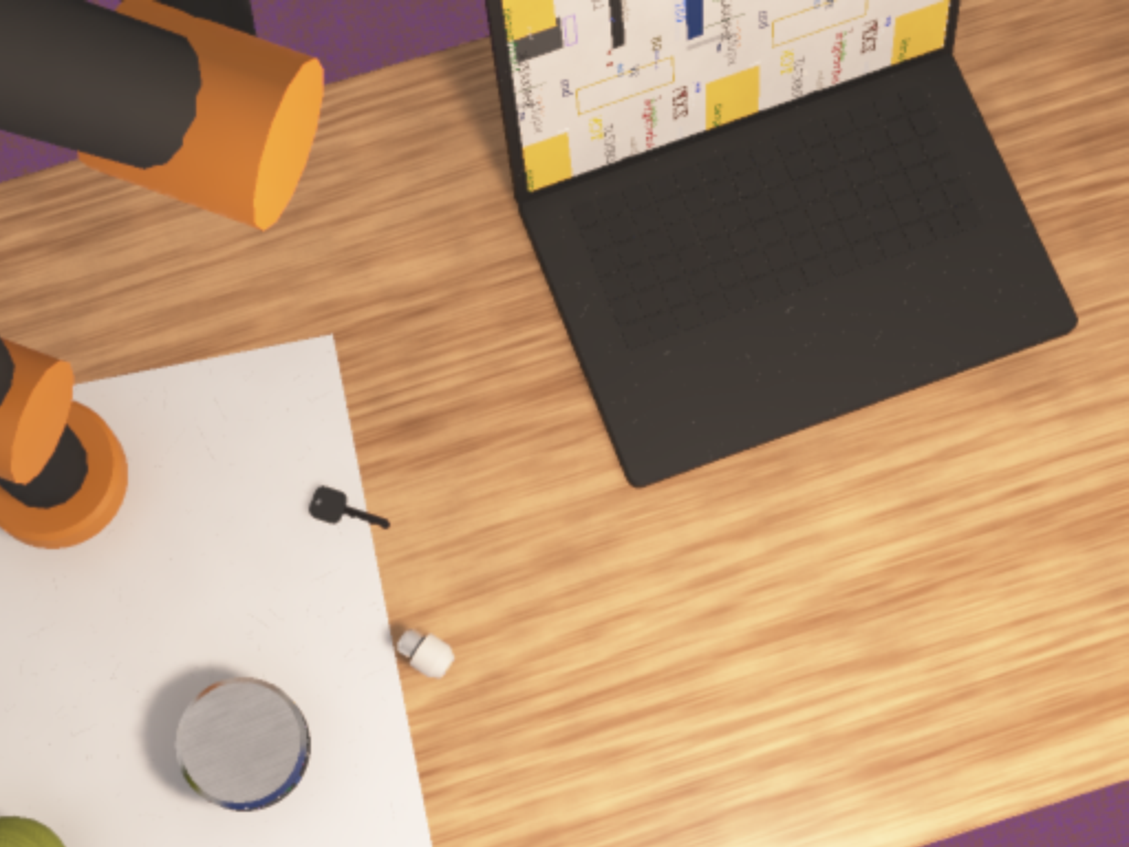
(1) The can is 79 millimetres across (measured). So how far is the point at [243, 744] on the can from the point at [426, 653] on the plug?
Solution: About 122 millimetres
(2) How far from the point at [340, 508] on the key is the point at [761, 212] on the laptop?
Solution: About 333 millimetres
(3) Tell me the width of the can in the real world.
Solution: 79 millimetres
